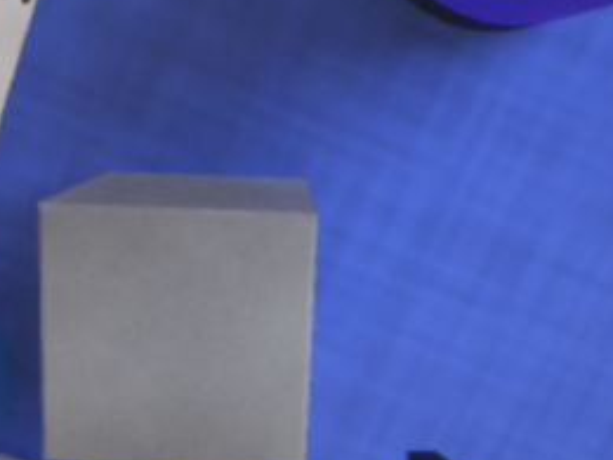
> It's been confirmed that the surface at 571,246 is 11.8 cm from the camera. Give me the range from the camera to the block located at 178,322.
8.1 cm
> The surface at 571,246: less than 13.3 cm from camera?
yep
